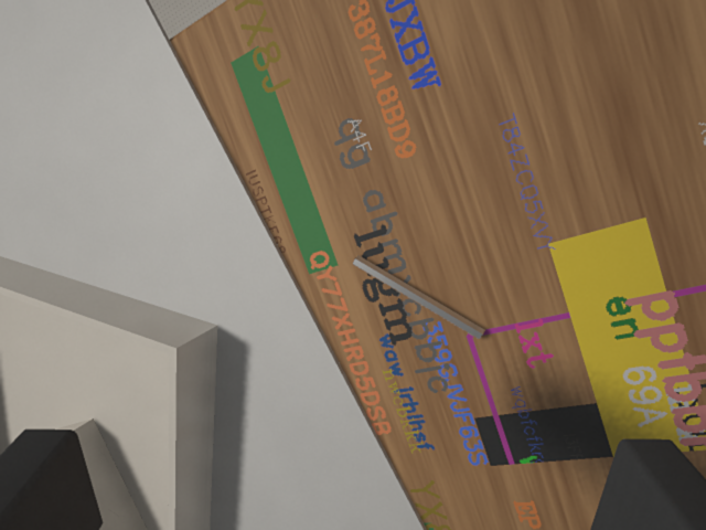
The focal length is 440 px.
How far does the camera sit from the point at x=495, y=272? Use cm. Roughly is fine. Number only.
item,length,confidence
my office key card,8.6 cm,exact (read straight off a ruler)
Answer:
15
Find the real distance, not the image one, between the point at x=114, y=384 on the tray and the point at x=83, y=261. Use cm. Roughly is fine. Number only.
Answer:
7
